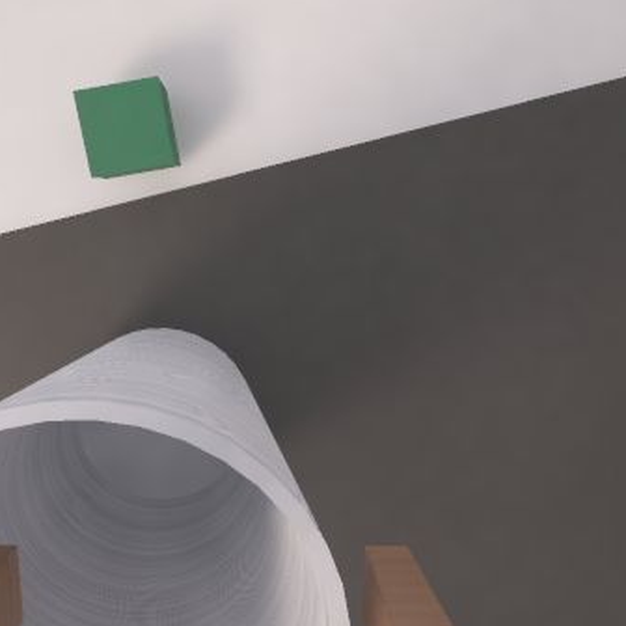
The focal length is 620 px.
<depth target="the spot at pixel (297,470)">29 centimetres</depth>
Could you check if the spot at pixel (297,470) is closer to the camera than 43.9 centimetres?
Yes
